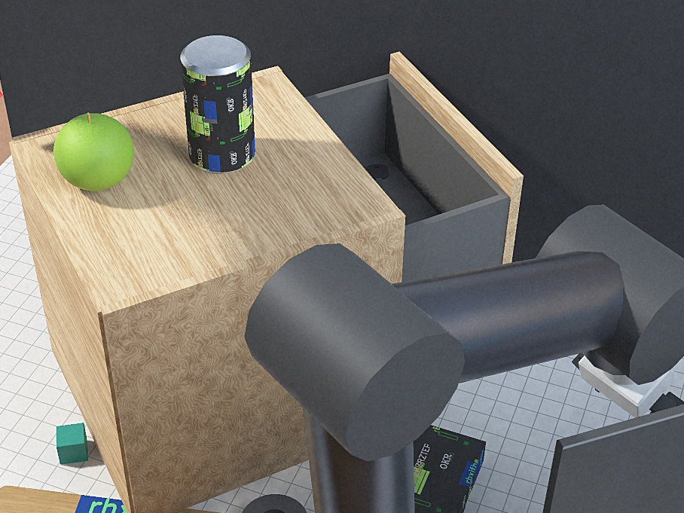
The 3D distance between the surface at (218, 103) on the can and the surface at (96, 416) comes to 14.1 inches.
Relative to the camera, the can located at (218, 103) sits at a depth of 45.6 inches.
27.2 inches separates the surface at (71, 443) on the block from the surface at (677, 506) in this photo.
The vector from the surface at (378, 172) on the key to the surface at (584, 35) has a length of 11.4 inches.
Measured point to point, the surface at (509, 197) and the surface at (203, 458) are 16 inches apart.
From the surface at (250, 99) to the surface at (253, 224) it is 4.8 inches.
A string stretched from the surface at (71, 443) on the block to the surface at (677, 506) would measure 27.2 inches.
